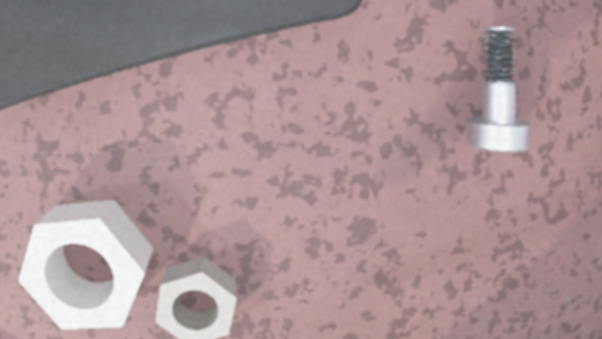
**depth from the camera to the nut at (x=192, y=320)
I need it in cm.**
16.5 cm

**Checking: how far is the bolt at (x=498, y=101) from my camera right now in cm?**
15.1 cm

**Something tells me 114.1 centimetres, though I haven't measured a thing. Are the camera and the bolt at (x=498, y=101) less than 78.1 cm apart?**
yes

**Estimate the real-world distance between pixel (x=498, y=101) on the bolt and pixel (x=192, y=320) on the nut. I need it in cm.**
12.9 cm

